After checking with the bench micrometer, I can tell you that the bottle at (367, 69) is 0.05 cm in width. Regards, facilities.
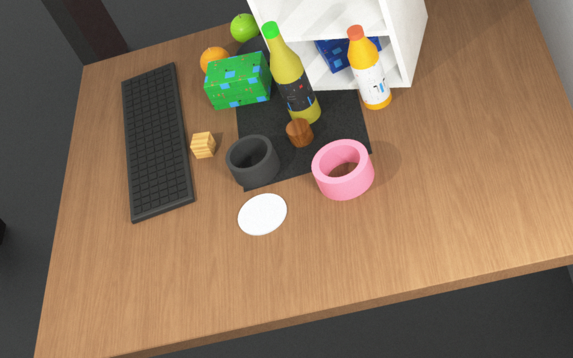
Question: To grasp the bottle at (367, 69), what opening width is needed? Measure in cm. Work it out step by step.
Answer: 0.05 cm can't be right, so I'll go by the picture.
Distance from the camera: about 159.8 cm
Opposite edges: (353, 71), (381, 62)
Size in the image = sqrt((381 - 353)^2 + (71 - 62)^2) = 29 px
Focal length: about 860 px
Physical size = distance from the camera * size in the image / focal length = 159.8 * 29 / 860 = 5.4 cm
